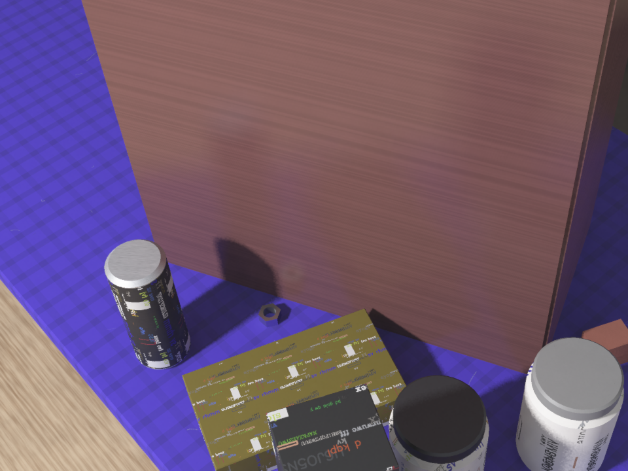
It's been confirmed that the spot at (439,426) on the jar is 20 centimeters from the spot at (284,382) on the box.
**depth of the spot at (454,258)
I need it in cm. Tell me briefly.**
99.9 centimeters.

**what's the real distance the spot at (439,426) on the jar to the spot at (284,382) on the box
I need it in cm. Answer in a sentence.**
I get 20 centimeters.

